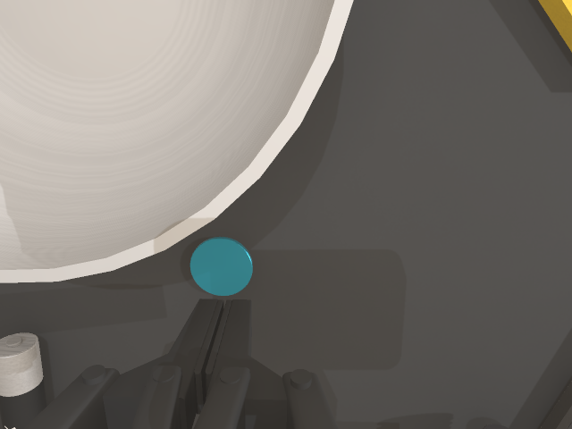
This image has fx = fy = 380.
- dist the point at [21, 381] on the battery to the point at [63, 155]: 3.3 in
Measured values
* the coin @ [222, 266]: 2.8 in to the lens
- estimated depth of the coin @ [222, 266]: 2.8 in
